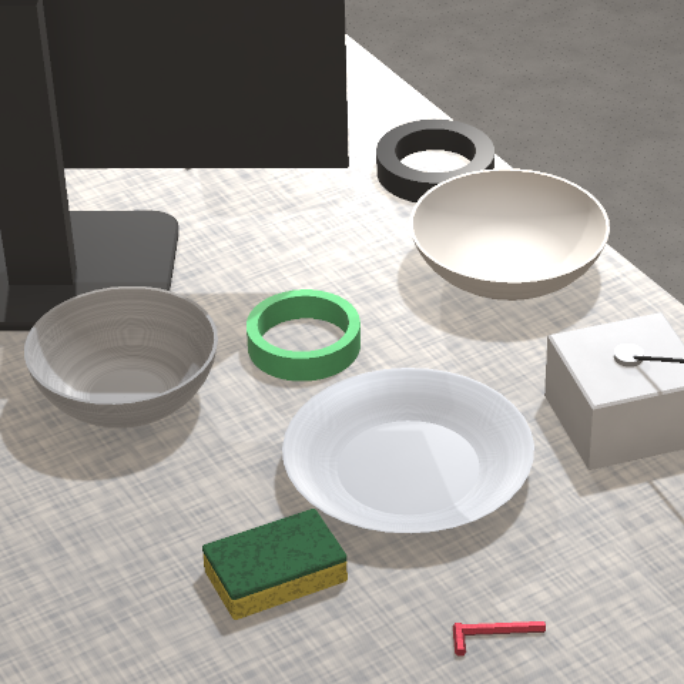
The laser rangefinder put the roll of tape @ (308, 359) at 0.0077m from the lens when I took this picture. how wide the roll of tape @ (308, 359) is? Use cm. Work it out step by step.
0.0077m can't be right, so I'll go by the picture.
Distance ≈ 166.7 cm
Endpoints: (247, 335), (359, 335)
Size in the image = 359 - 247 = 112 px
Focal length ≈ 2020 px
True size = distance · size in the image / focal length = 166.7 · 112 / 2020 = 9.2 cm
